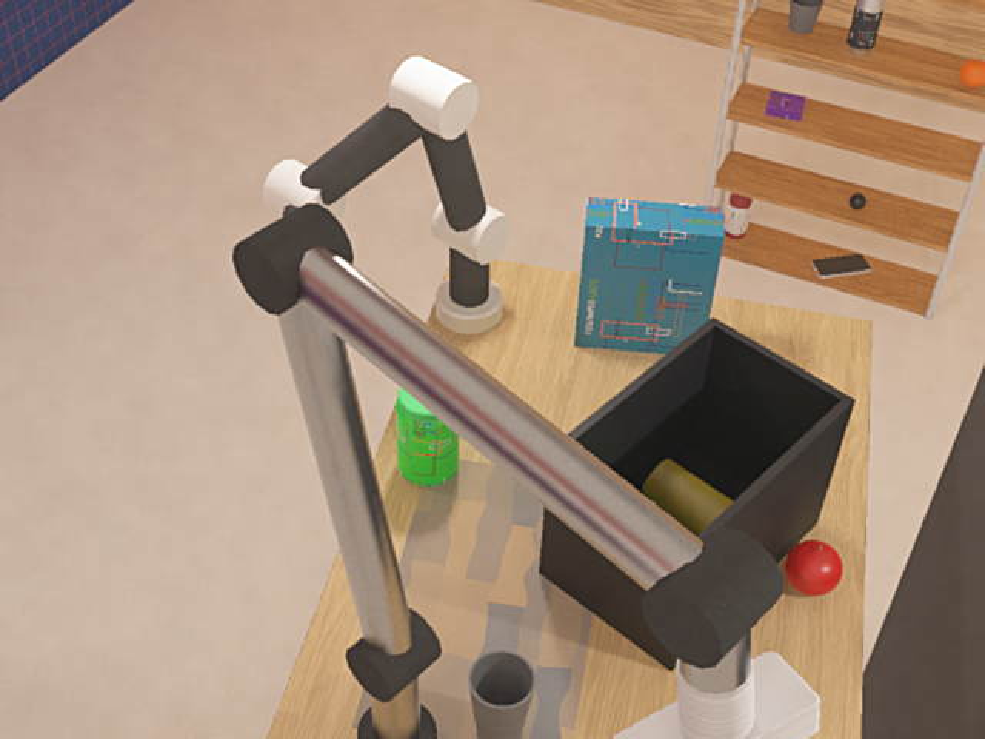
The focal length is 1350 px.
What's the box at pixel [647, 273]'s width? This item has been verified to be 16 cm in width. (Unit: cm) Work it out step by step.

Actual size ≈ 16.0 cm (as stated)
So the width is 16.0 cm.
